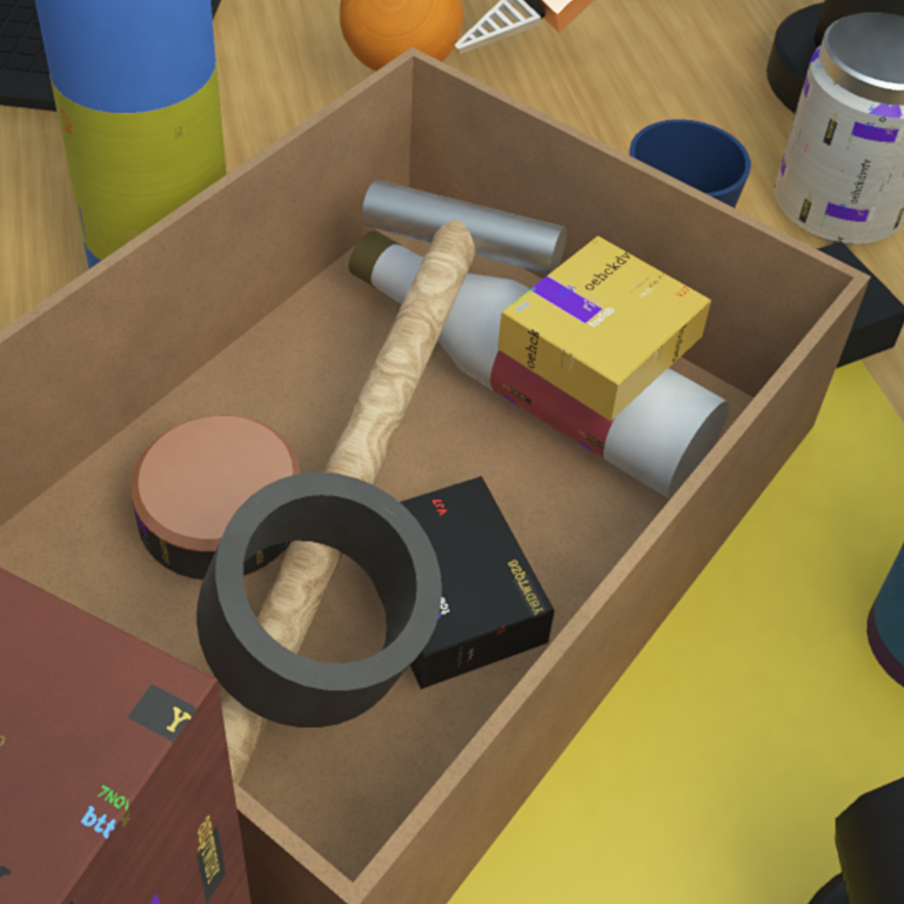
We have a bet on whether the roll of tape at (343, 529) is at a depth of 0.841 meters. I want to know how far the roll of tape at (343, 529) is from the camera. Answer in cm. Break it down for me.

True span: about 9.5 cm
Opposite edges: (214, 556), (423, 646)
Span in pixels = sqrt((423 - 214)^2 + (646 - 556)^2) = 228 px
Focal length: about 1340 px
Distance from the camera = focal length * true span / span in pixels = 1340 * 9.5 / 228 = 55.8 cm
